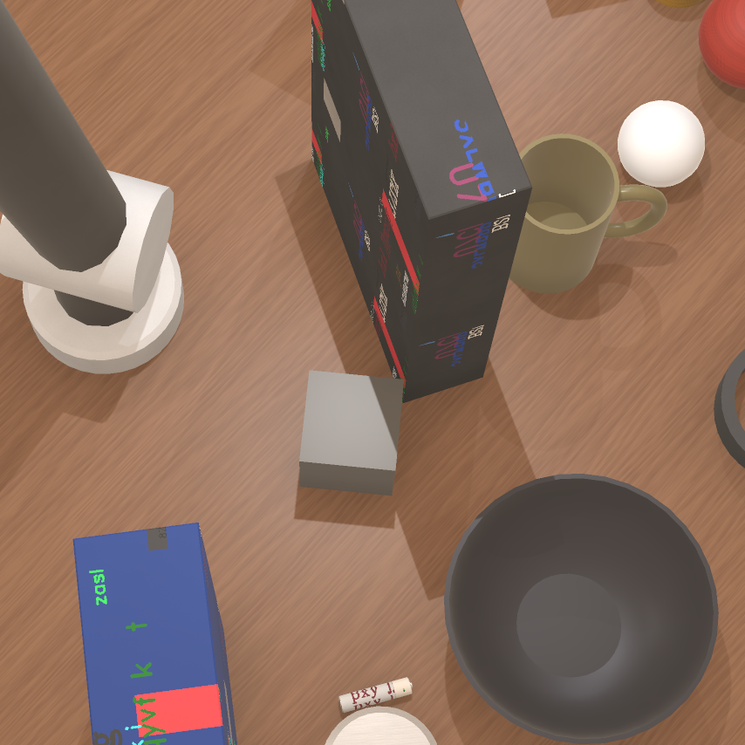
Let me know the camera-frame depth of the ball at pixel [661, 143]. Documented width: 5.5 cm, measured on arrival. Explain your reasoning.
Physical size ≈ 5.5 cm (as stated)
Opposite edges: (618, 143), (704, 143)
Size in pixels = 704 - 618 = 86 px
Focal length ≈ 1930 px
Distance from the camera = focal length × physical size / size in pixels = 1930 × 5.5 / 86 = 123.4 cm
